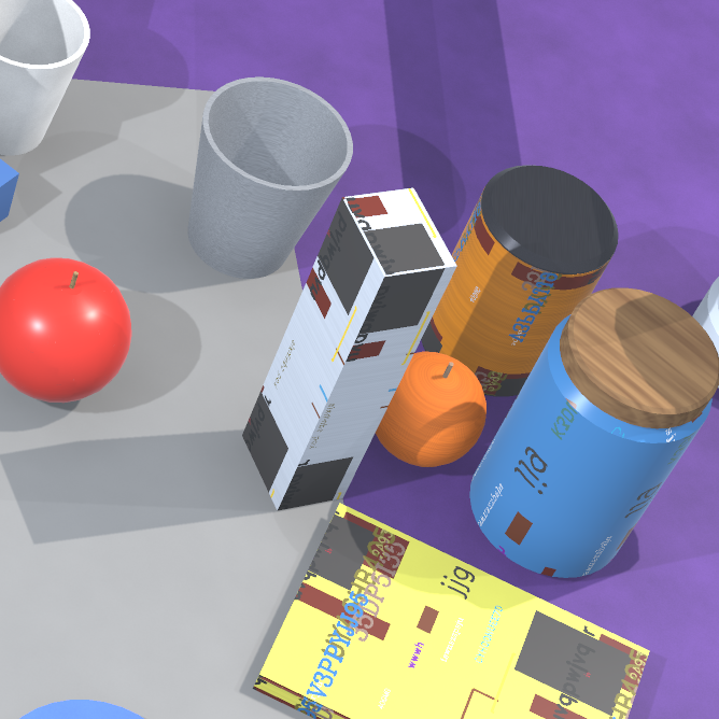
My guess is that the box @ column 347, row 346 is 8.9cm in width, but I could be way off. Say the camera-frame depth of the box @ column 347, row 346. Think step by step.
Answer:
Real size ≈ 6.1 cm
Opposite edges: (289, 325), (403, 373)
Size in the image = √((403 − 289)² + (373 − 325)²) = 124 px
Focal length ≈ 2350 px
Distance = focal length × real size ÷ size in the image = 2350 × 6.1 ÷ 124 = 115.6 cm
